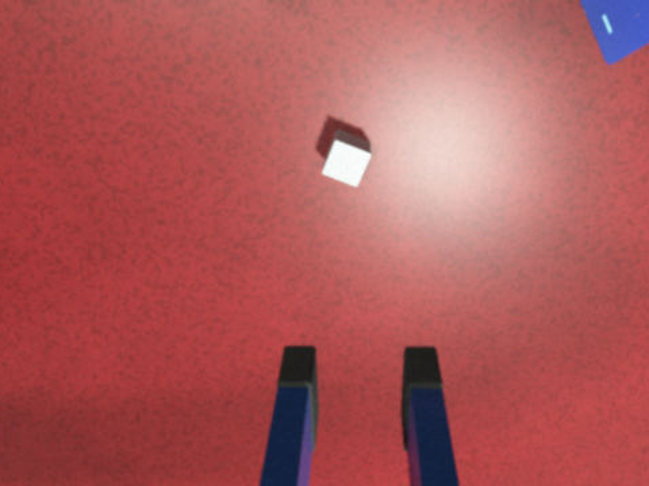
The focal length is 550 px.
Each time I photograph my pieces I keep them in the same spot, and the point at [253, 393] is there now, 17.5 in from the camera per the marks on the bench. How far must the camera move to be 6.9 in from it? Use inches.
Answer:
That would be 10.6 in.
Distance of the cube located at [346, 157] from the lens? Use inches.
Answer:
12.5 in.
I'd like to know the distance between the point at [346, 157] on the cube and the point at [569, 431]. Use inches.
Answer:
It comes to 12.3 in.
